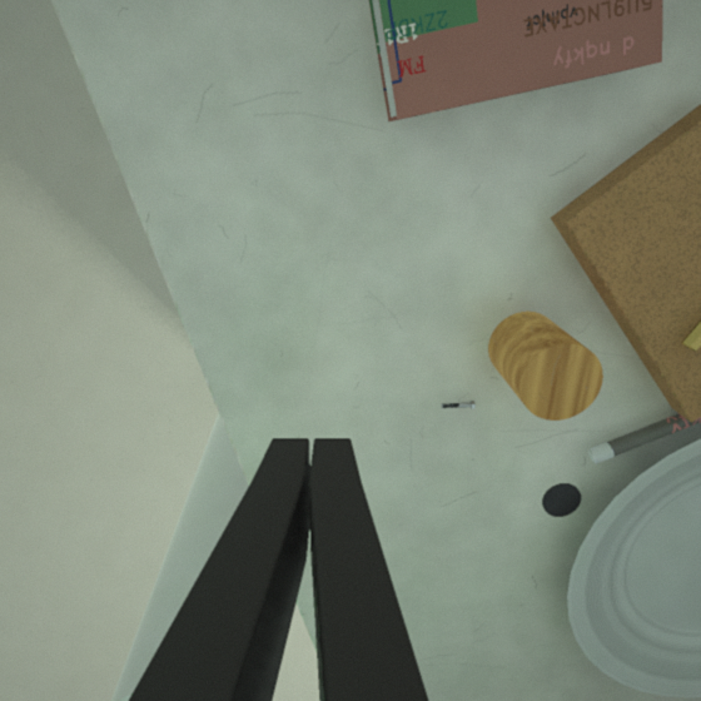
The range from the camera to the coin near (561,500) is 35.3 centimeters.
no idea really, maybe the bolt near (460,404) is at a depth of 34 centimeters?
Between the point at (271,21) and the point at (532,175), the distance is 14.7 centimeters.
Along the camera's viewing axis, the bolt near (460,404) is 32.2 centimeters out.
